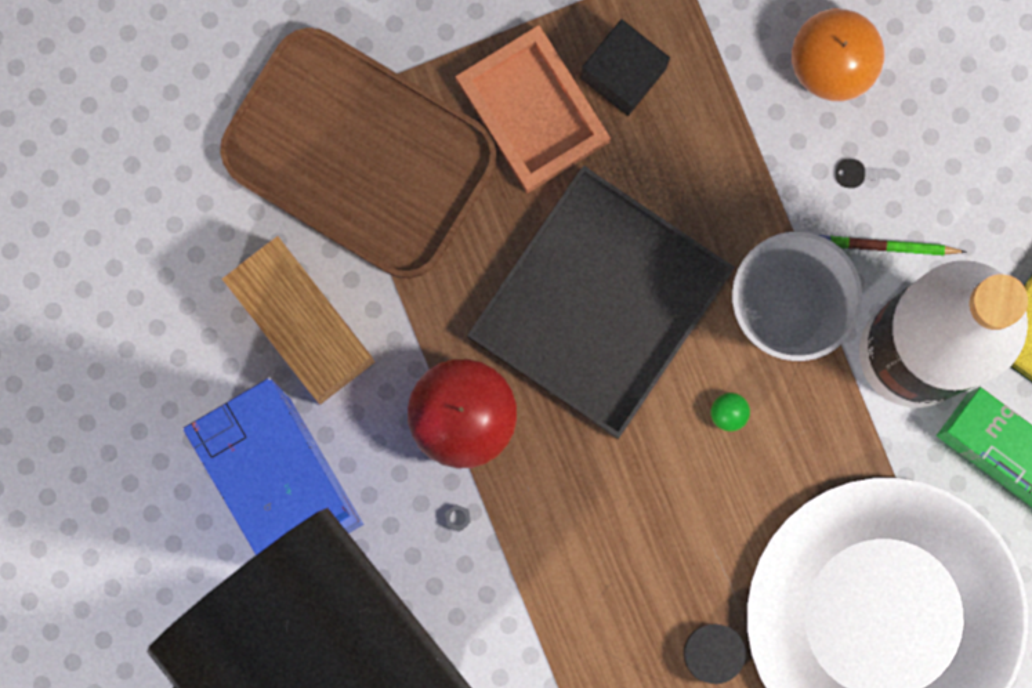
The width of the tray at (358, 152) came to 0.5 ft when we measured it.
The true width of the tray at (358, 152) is 0.5 ft.
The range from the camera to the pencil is 7.4 ft.
